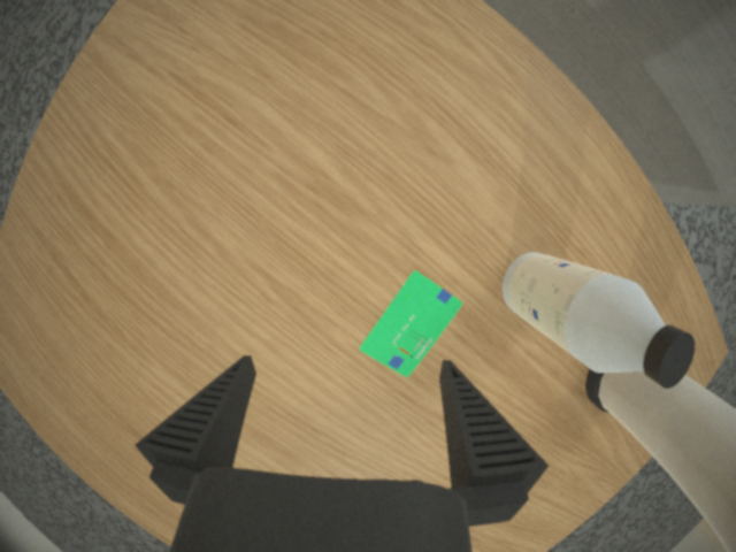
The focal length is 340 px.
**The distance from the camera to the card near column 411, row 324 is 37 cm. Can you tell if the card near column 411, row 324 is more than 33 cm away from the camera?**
Yes.

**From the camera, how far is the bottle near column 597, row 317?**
20 cm.

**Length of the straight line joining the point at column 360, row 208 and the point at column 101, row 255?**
34 cm.

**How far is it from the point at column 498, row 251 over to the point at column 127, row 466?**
66 cm.

